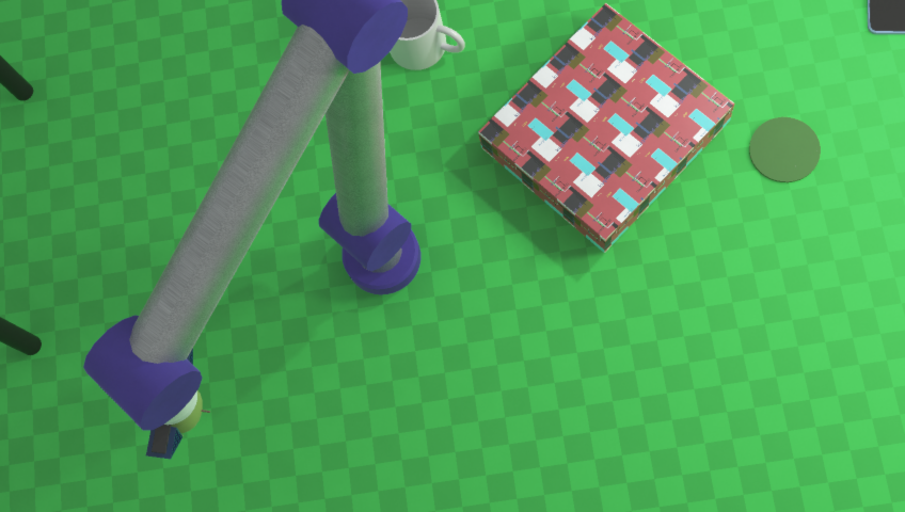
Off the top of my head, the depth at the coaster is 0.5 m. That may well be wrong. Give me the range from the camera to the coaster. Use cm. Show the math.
Physical span ≈ 9.2 cm
Edges: (749, 149), (820, 149)
Apparent span = 820 - 749 = 71 px
Focal length ≈ 1240 px
Distance from the camera = focal length * physical span / apparent span = 1240 * 9.2 / 71 = 160.7 cm
